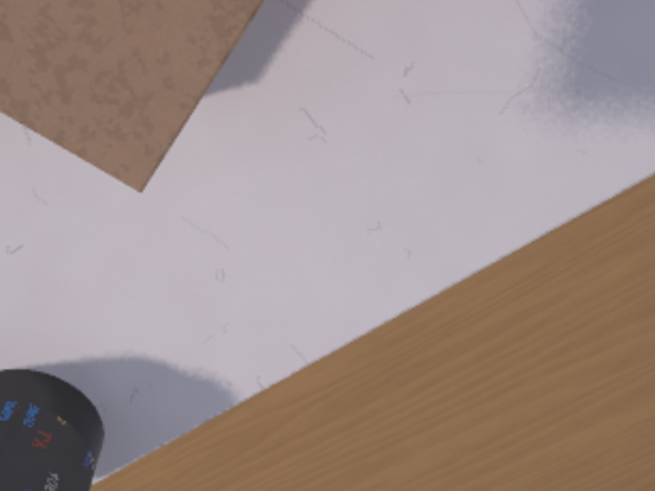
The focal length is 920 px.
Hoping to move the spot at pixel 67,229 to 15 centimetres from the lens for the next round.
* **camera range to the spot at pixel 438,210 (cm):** 24.4
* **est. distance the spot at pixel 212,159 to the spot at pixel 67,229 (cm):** 4.5
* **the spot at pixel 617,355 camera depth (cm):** 103.5
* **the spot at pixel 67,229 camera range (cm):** 24.7
